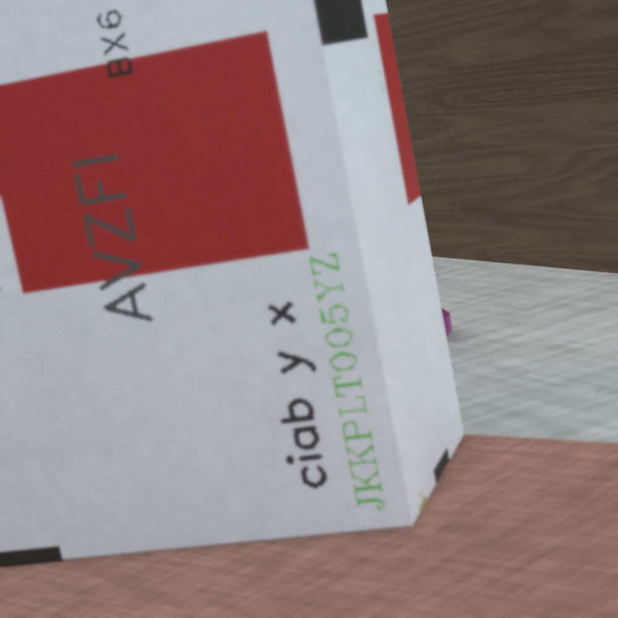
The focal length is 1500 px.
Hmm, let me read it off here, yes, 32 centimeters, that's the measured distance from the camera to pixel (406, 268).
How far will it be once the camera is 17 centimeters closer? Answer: 15 centimeters
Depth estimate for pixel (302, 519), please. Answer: about 30.1 centimeters
